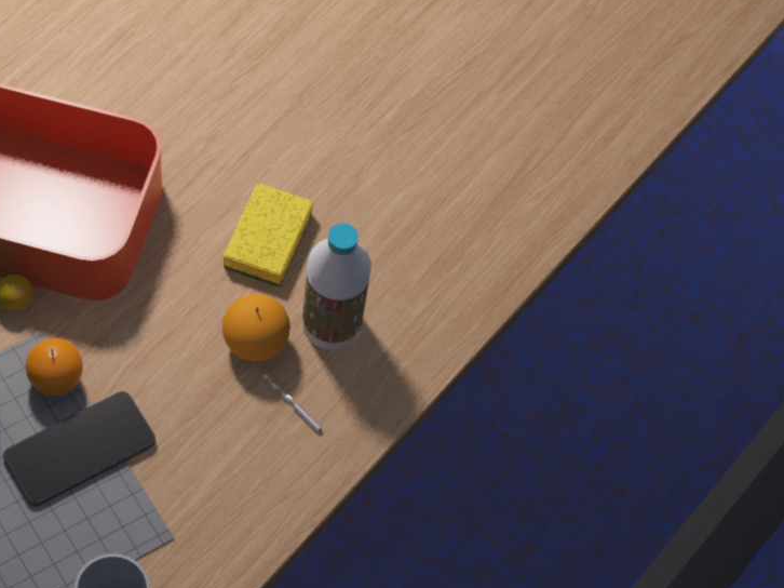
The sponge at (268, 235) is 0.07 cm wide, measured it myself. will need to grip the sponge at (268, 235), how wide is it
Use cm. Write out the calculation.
0.07 cm can't be right, so I'll go by the picture.
Distance: about 206.0 cm
Edges: (239, 222), (297, 247)
Span in pixels = sqrt((297 - 239)^2 + (247 - 222)^2) = 63 px
Focal length: about 1880 px
Physical span = distance * span in pixels / focal length = 206.0 * 63 / 1880 = 6.9 cm
